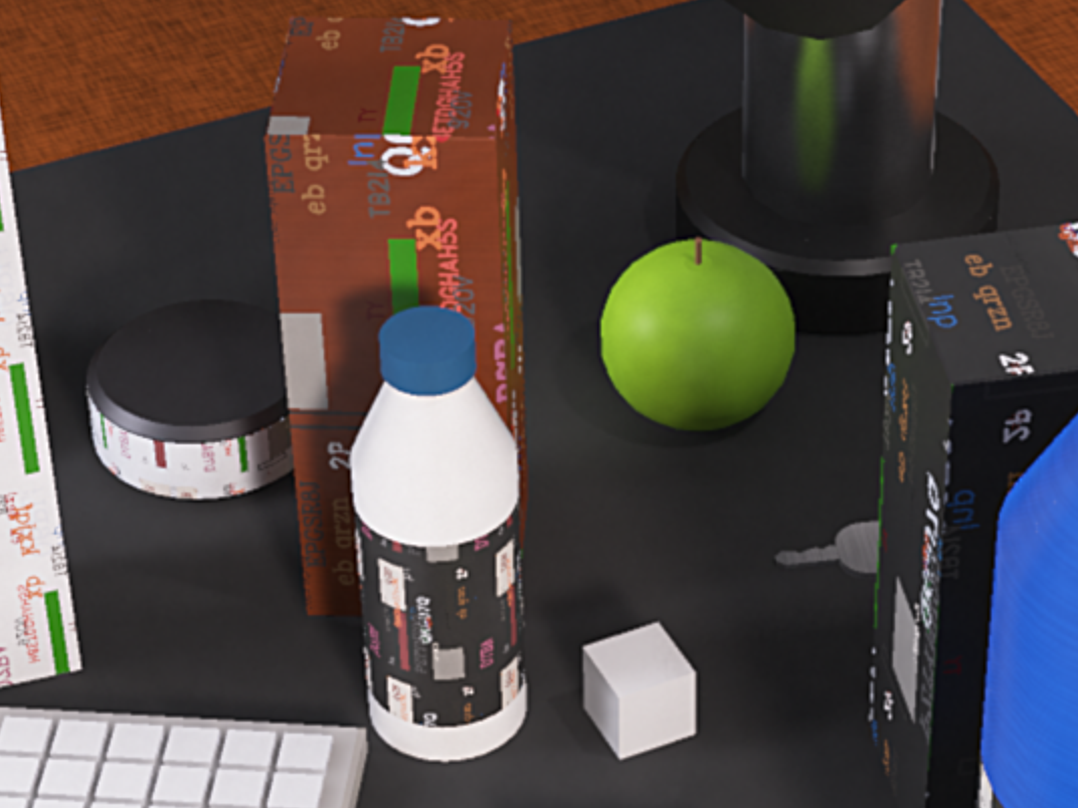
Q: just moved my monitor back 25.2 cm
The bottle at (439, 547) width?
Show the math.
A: Depth ≈ 115.9 cm
Edge pixels: (357, 537), (520, 528)
Apparent size = √((520 − 357)² + (537 − 528)²) = 163 px
Focal length ≈ 3590 px
Actual size = depth × apparent size / focal length = 115.9 × 163 / 3590 = 5.3 cm
